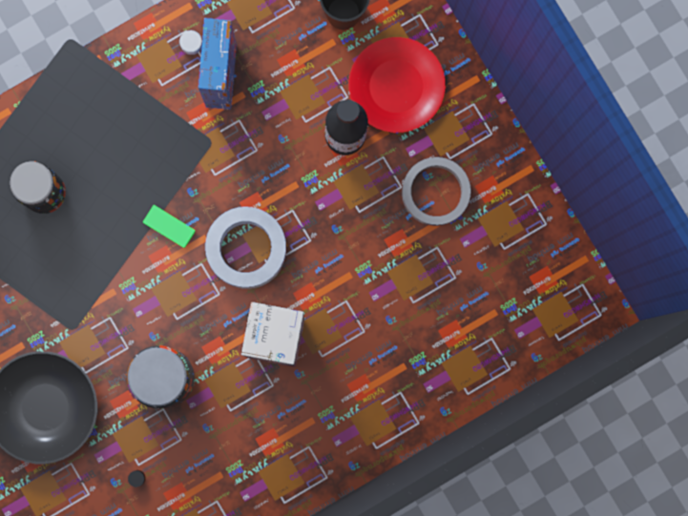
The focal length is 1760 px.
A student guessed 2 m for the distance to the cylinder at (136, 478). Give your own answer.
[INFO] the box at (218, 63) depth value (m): 2.45
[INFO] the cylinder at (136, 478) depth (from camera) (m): 2.54
